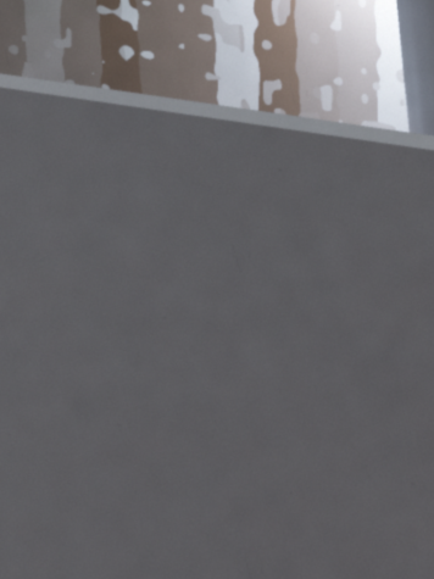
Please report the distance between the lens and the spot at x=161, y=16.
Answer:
311 cm
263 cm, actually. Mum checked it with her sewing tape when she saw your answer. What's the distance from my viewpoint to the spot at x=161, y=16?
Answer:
263 cm
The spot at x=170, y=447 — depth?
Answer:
156 cm
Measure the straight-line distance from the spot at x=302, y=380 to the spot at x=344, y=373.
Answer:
2 cm
